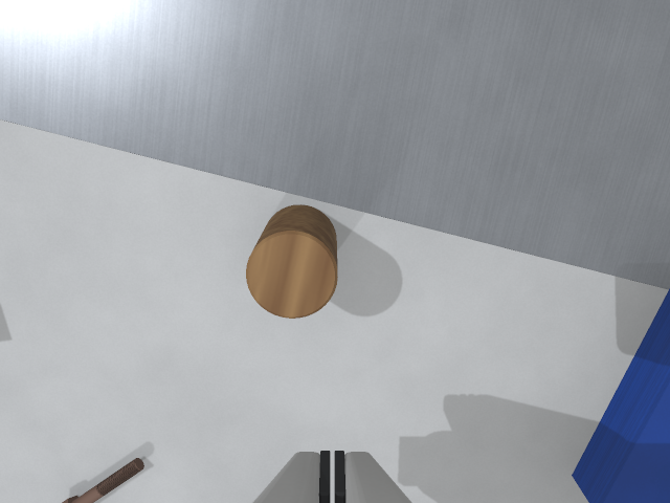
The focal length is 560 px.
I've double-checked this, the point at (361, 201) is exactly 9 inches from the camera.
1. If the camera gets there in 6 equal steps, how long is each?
1.5 inches
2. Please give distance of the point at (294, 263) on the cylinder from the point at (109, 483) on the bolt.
6 inches
